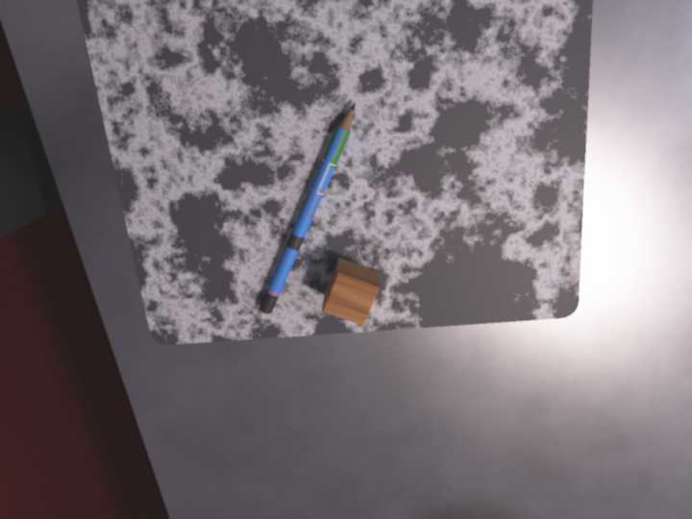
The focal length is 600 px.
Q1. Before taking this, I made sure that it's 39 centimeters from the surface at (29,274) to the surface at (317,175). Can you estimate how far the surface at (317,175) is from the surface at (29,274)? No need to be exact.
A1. I get 39 centimeters.

